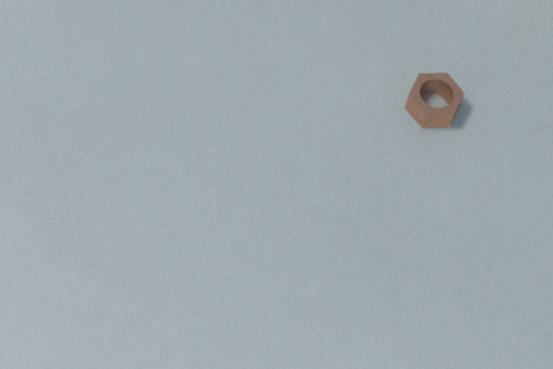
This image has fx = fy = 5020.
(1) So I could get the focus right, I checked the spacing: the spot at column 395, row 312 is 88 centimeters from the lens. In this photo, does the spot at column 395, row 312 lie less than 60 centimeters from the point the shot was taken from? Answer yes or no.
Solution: no
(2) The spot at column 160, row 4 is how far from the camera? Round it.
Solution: 91 centimeters
